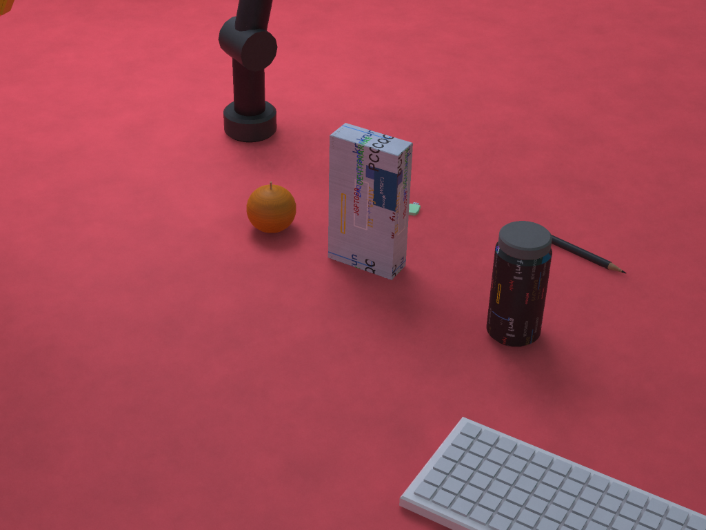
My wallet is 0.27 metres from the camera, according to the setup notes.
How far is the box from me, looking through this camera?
1.34 metres.
